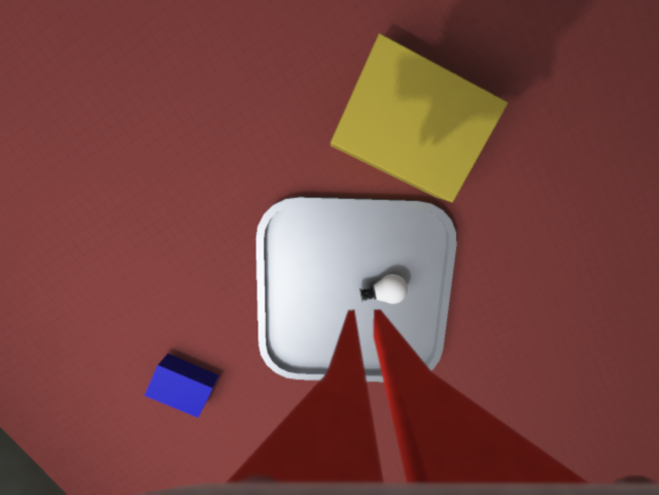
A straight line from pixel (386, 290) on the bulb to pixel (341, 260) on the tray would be 5.1 centimeters long.
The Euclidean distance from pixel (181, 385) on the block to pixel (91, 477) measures 19.1 centimeters.
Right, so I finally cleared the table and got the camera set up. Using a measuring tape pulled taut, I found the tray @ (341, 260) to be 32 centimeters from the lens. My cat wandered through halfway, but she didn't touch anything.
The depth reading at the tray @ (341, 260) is 32 centimeters.
